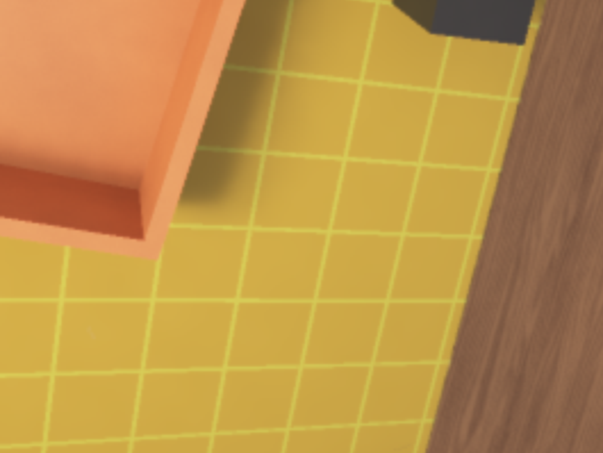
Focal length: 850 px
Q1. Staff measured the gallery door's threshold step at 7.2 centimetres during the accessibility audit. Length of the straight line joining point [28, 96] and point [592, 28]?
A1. 117.6 centimetres.

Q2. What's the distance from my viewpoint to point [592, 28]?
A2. 132.9 centimetres.

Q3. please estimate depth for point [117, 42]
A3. 34.2 centimetres.

